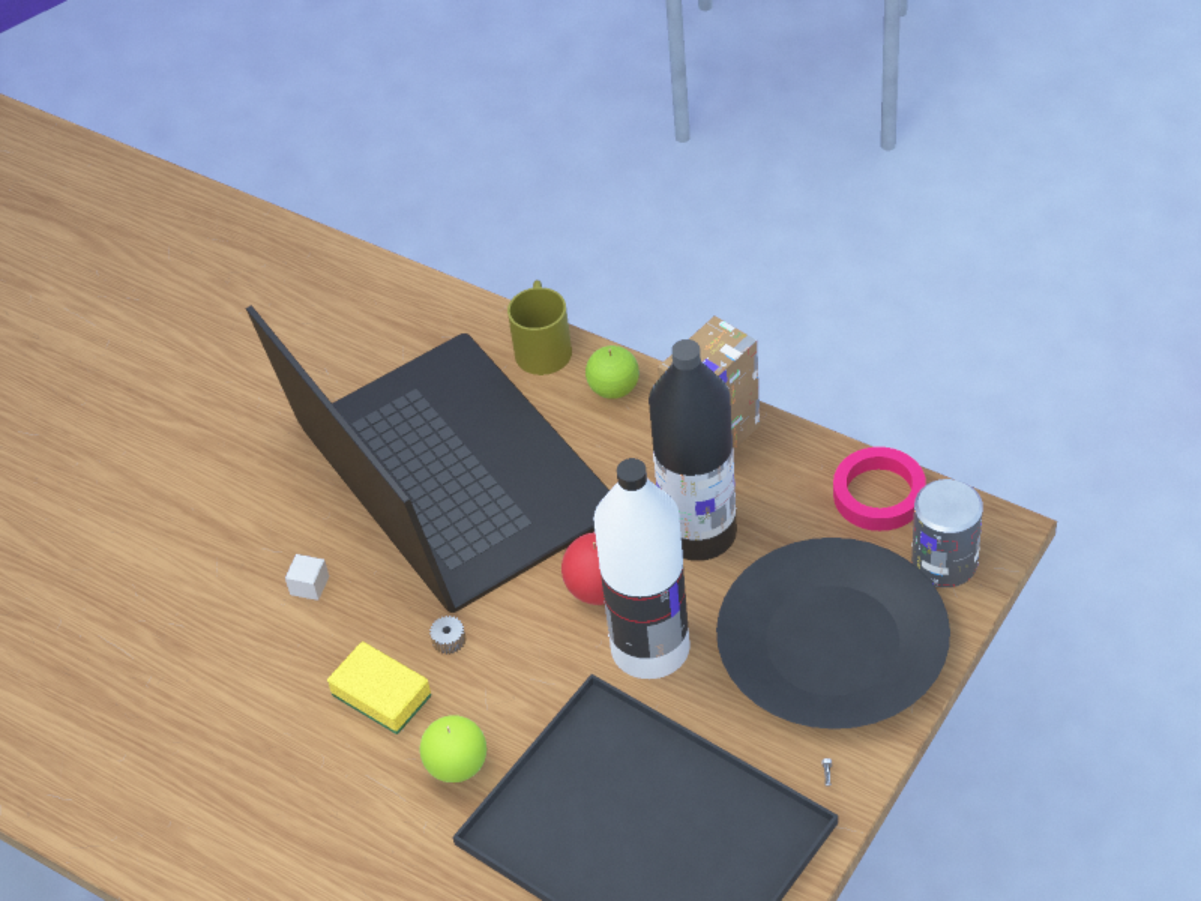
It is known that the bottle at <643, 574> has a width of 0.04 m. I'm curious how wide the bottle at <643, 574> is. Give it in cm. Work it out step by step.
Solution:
Actual size = 4.0 cm (given)
Answer: 4.0 cm
